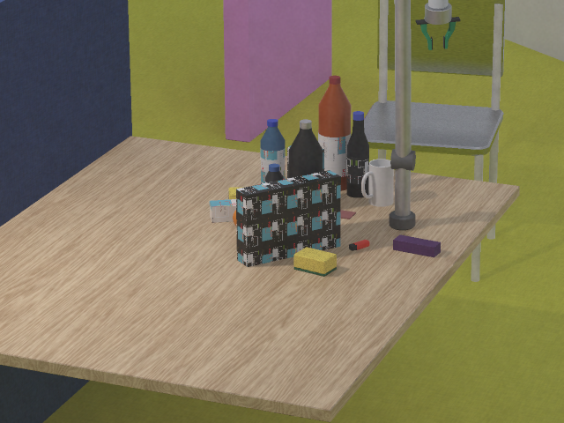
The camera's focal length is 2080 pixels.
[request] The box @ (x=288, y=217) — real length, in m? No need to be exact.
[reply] 0.3 m
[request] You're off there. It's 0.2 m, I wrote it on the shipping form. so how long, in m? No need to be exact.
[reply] 0.2 m
